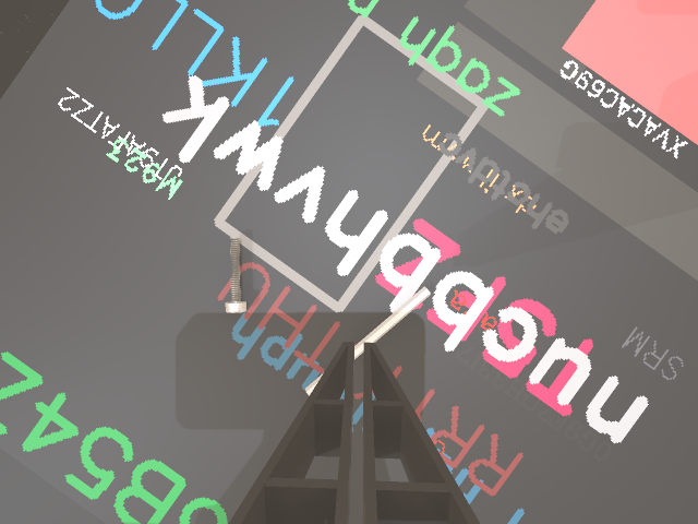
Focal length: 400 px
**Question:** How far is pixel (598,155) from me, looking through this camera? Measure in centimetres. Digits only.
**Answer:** 15.1

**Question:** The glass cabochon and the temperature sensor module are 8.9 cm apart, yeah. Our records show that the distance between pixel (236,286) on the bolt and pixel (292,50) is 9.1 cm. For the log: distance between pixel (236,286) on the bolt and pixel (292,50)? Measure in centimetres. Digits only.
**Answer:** 9.1

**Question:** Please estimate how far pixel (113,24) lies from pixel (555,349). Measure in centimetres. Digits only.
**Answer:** 20.7

